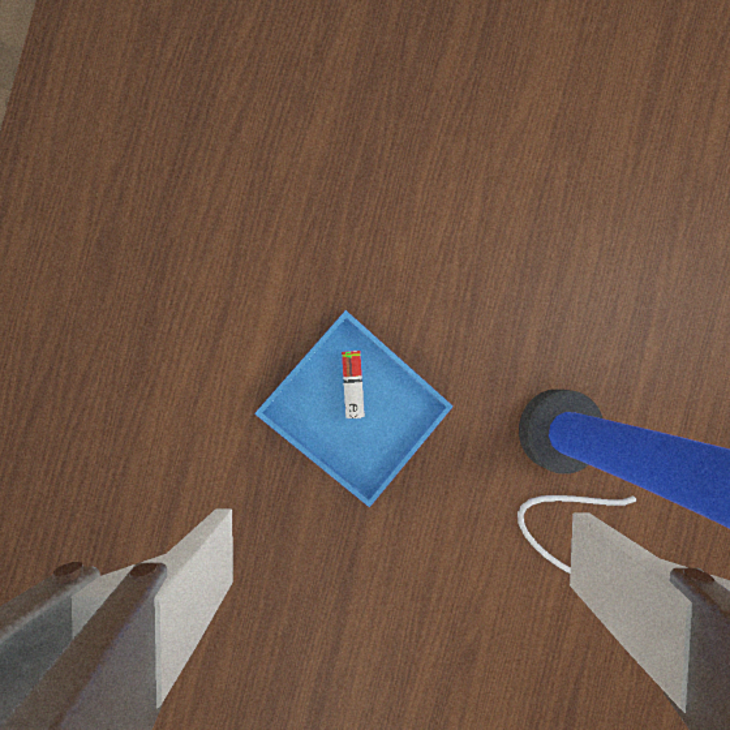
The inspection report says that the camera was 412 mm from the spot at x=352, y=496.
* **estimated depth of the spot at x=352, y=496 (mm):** 412
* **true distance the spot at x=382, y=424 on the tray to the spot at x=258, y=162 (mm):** 332
